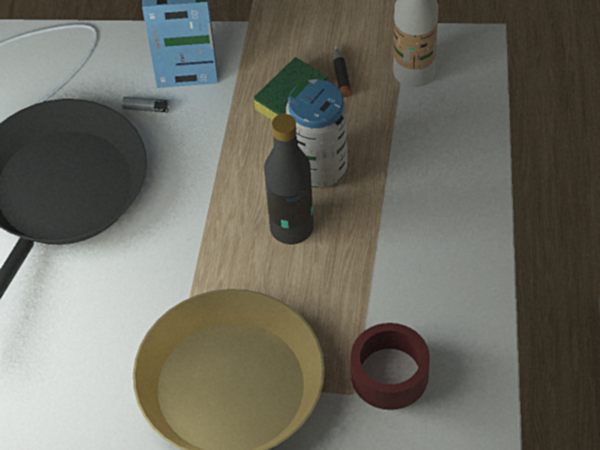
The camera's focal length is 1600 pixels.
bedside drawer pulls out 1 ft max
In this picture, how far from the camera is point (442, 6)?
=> Roughly 11.3 ft.
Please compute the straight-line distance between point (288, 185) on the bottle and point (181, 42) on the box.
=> Roughly 1 ft.
